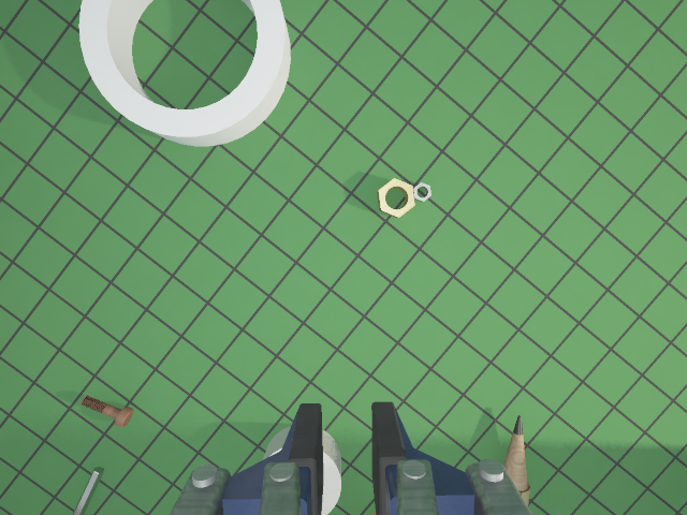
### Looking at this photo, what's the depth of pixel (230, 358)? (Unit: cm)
The camera is separated from pixel (230, 358) by 23.6 cm.

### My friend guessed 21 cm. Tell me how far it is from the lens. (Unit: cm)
Along the camera's viewing axis, pixel (230, 358) is 23.6 cm out.

